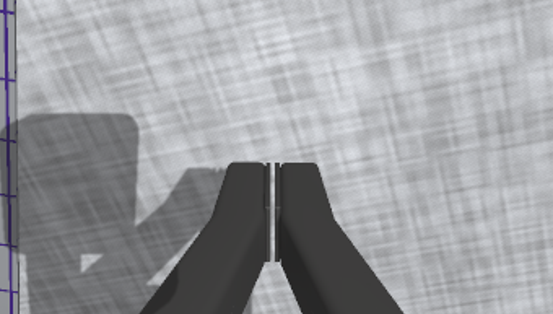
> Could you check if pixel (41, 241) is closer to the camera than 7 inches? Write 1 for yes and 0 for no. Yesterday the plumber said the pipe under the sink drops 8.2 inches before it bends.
0.
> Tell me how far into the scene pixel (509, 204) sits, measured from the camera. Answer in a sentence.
Pixel (509, 204) sits 8.5 inches from the camera.
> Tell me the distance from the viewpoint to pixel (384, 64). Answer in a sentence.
The z-distance from the camera to pixel (384, 64) is 7.5 inches.
